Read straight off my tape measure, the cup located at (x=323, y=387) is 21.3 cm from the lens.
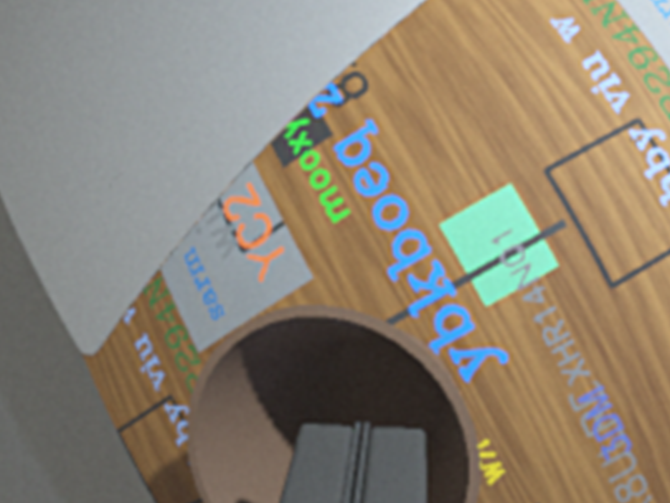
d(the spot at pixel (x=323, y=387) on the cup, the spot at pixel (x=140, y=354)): 11 cm.
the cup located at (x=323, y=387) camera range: 21.3 cm.
